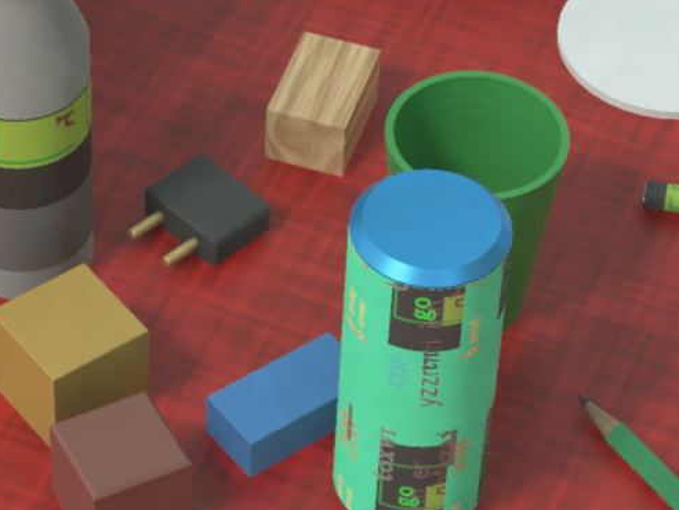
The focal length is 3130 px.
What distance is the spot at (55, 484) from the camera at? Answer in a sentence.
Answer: The distance from the camera to the spot at (55, 484) is 42.9 in.
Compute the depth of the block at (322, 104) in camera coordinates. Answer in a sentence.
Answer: The depth of the block at (322, 104) is 47.3 in.
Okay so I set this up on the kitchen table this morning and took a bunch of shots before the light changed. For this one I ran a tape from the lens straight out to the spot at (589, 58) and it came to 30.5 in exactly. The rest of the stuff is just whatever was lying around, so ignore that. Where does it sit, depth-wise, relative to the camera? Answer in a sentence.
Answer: The spot at (589, 58) sits 30.5 in from the camera.
